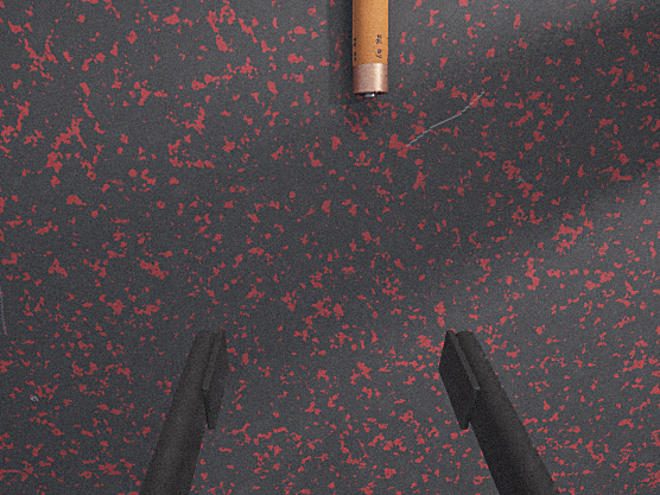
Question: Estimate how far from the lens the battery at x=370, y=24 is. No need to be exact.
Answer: About 0.15 m

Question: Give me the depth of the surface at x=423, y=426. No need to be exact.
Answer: About 0.22 m

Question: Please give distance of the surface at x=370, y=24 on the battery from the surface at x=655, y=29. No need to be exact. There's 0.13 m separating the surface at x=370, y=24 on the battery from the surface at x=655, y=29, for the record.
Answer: 0.13 m

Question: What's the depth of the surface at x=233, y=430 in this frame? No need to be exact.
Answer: About 0.21 m

